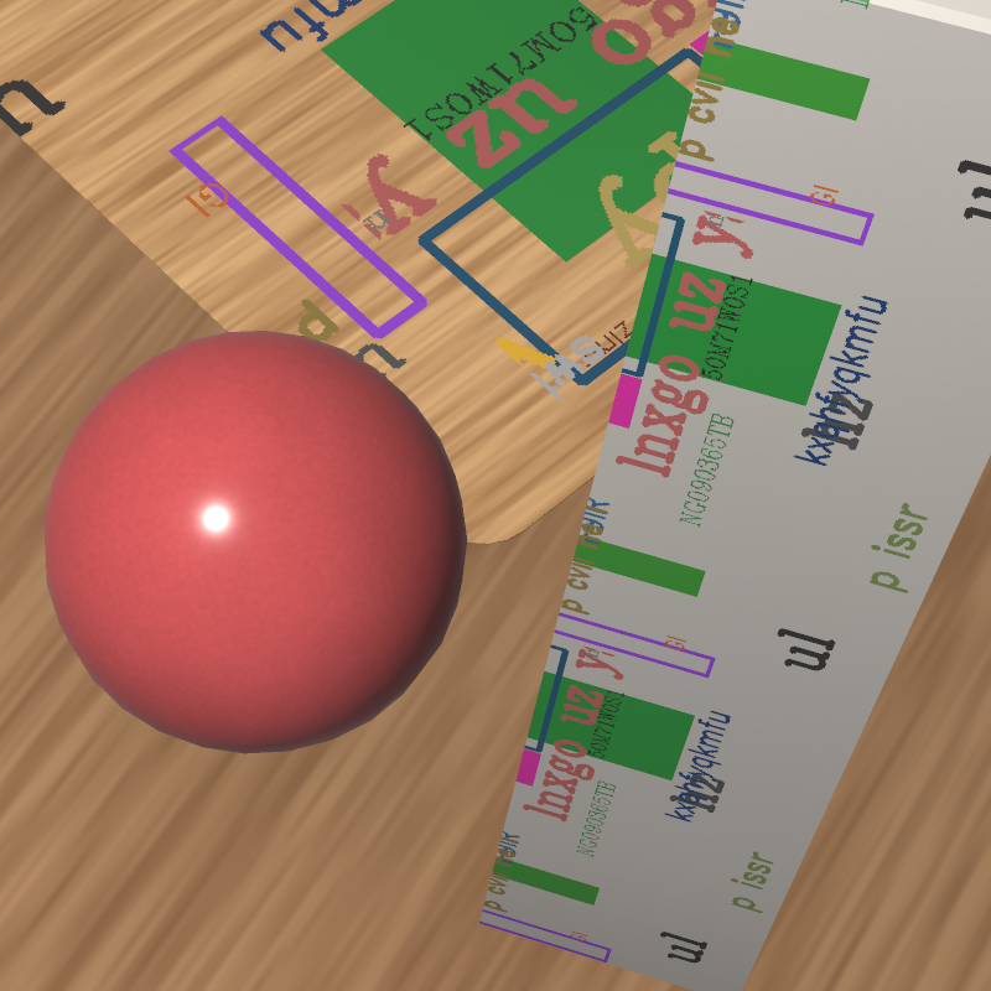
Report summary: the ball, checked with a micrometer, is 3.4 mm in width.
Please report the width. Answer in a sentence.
3.4 mm can't be right. It looks like about 55 mm.
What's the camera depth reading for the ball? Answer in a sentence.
The depth is 365 mm.
